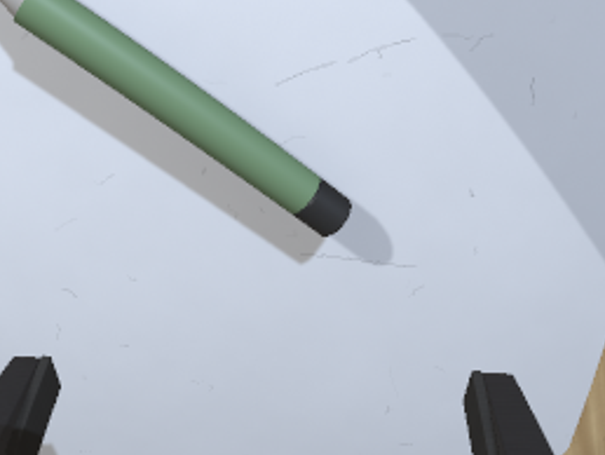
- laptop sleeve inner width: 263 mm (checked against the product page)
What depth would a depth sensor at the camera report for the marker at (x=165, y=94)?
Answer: About 180 mm
